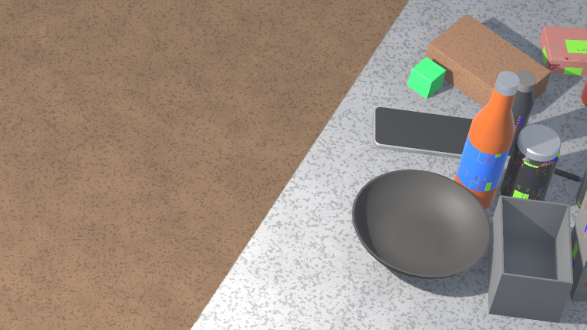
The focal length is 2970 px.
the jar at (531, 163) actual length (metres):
0.1
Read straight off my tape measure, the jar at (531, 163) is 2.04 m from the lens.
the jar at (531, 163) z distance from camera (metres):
2.04
